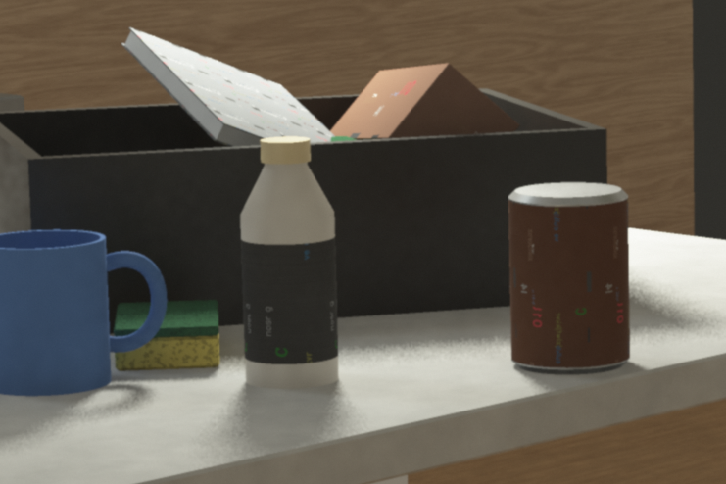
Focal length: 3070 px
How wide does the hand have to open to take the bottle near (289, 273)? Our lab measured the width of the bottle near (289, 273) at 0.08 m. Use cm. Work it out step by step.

True size ≈ 8.0 cm (as stated)
So the width is 8.0 cm.
